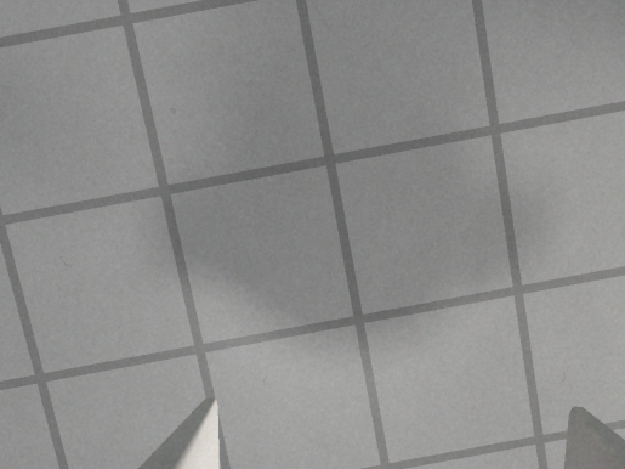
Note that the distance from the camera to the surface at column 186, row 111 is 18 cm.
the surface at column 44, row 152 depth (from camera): 18.2 cm
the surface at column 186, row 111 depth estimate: 18 cm
